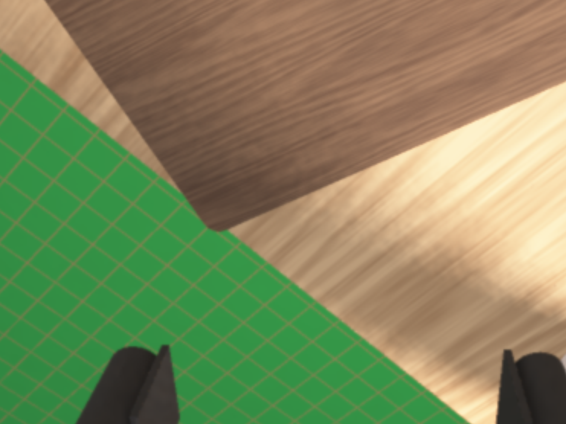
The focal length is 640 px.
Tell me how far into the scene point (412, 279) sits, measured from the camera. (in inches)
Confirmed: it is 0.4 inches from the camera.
It looks closer to 14.3 inches, so I'd double-check that 0.4 inches.
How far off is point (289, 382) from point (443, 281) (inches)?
Around 38.1 inches.
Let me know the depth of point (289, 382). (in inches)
50.5 inches or so.
